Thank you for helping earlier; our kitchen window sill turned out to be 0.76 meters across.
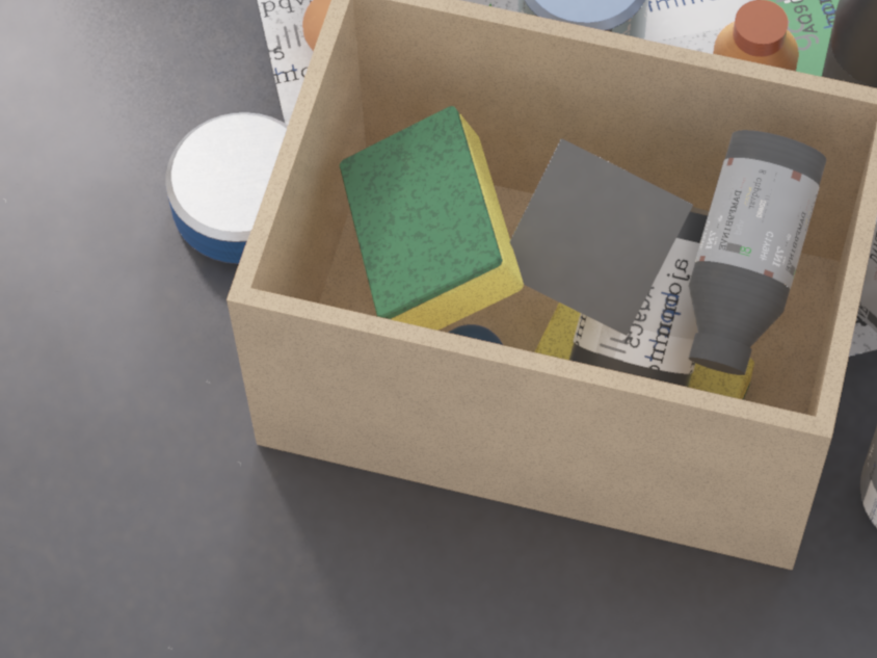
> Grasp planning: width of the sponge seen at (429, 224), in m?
about 0.07 meters
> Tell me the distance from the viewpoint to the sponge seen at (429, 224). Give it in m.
about 1.23 meters
